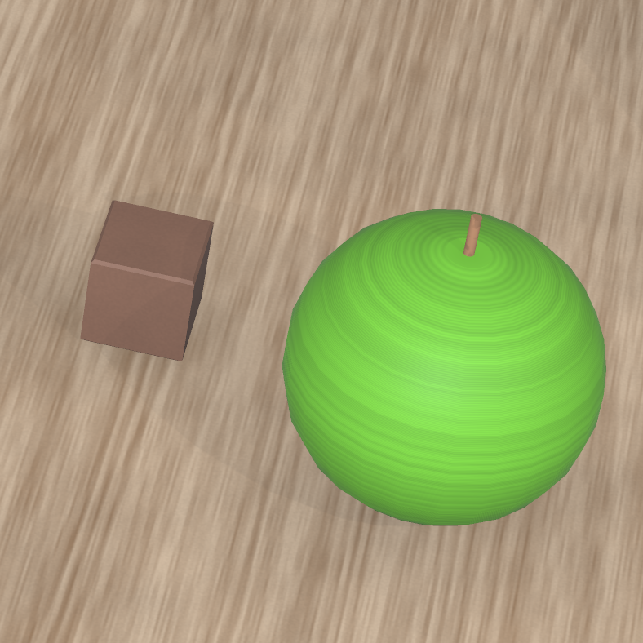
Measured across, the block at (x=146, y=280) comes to 2.7 centimeters.
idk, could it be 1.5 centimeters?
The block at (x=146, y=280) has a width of 2.7 centimeters.
